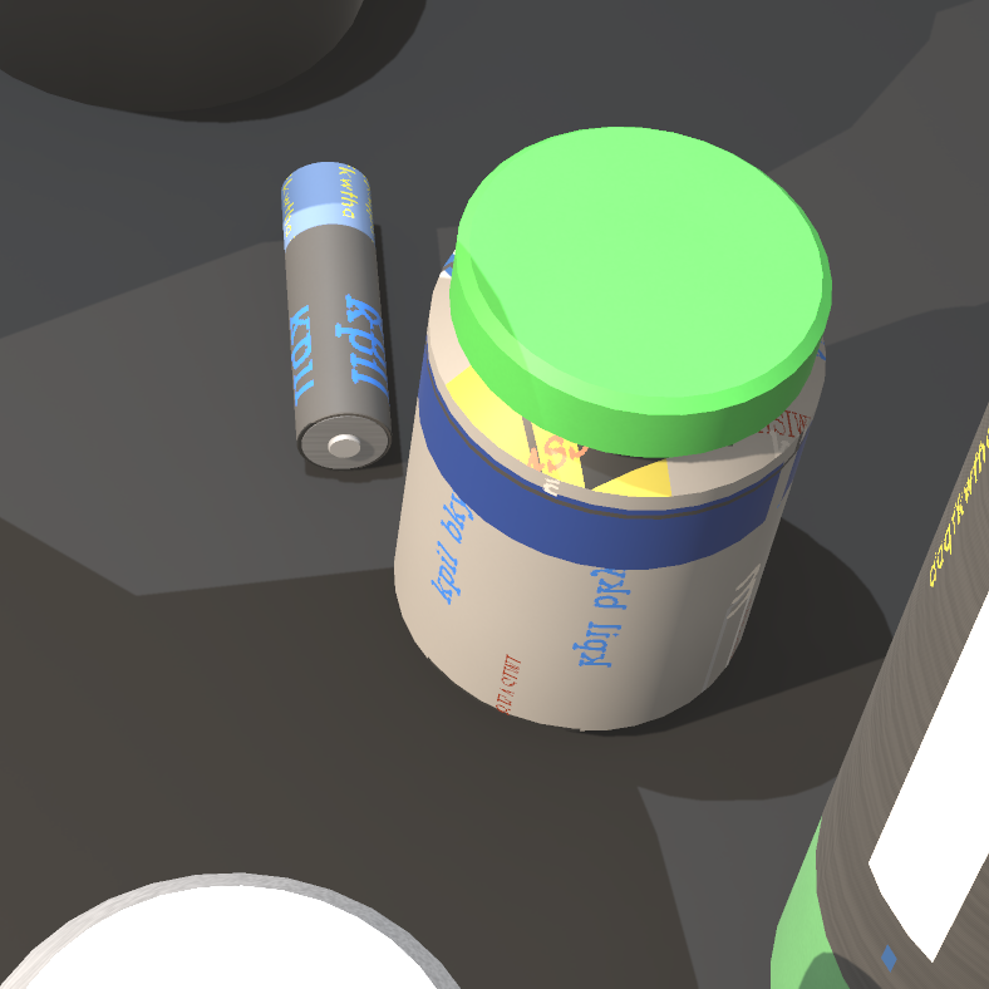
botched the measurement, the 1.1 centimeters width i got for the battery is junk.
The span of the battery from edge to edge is 1.8 centimeters.
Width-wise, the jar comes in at 6.5 centimeters.
